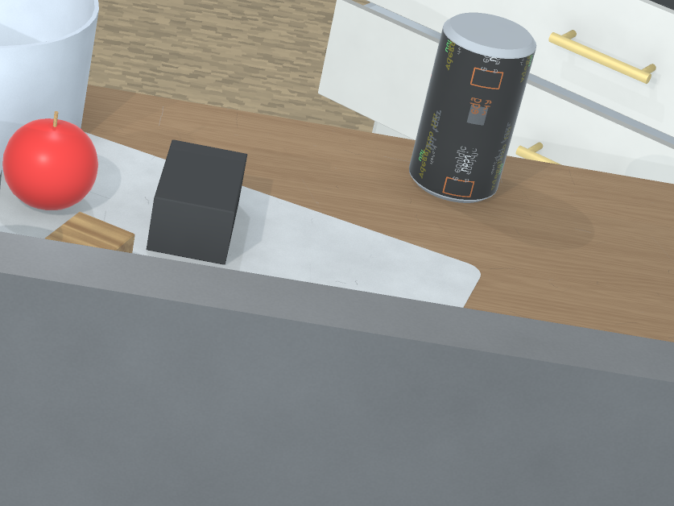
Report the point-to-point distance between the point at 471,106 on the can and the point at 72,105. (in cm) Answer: 27.4 centimetres
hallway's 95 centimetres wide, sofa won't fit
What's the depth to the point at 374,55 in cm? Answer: 190.2 centimetres
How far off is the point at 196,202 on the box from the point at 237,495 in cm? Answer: 58.3 centimetres
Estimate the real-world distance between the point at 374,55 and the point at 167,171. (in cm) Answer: 85.9 centimetres
